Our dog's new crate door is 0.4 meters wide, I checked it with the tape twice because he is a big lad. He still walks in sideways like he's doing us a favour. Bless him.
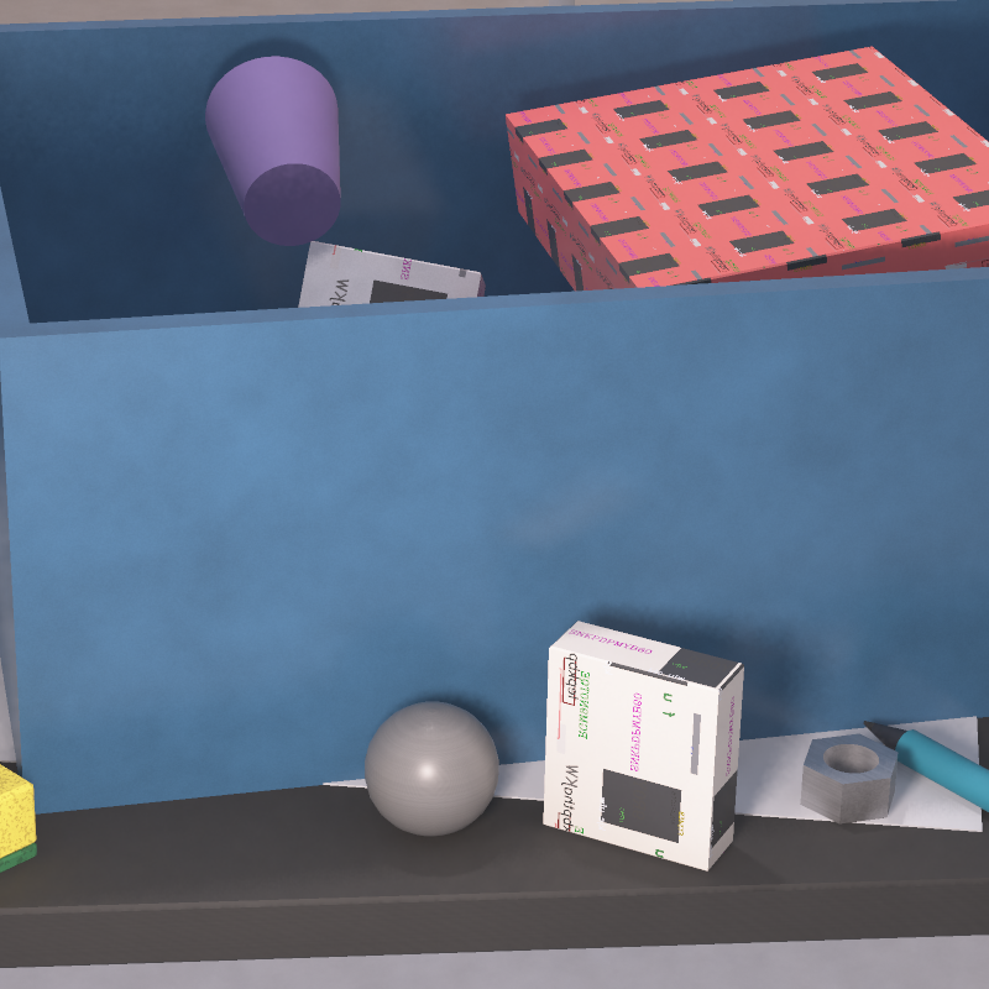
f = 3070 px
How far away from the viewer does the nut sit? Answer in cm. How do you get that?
Actual span ≈ 4.0 cm
Edges: (802, 774), (894, 782)
Span in the image = √((894 - 802)² + (782 - 774)²) = 92 px
Depth = focal length × actual span / span in the image = 3070 × 4.0 / 92 = 133.5 cm
